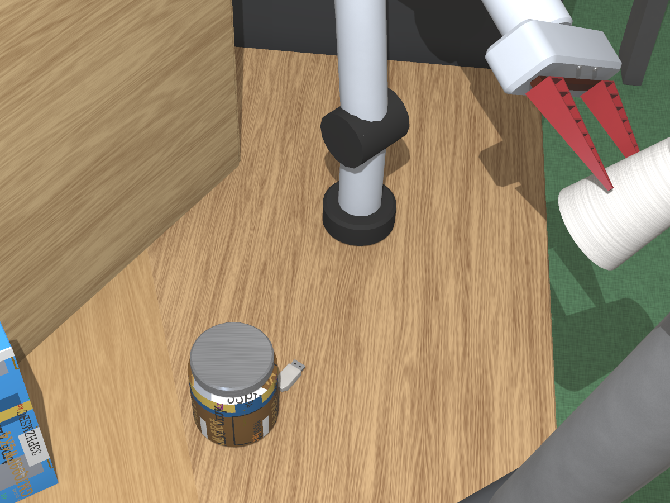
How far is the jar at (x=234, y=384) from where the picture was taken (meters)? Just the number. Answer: 0.966
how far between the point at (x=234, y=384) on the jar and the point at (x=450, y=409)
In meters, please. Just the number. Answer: 0.242
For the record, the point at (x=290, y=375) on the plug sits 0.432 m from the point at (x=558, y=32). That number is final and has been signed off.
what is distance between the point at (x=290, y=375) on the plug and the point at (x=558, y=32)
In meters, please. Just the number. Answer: 0.432
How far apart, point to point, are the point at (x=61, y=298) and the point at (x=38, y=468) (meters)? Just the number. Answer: 0.199
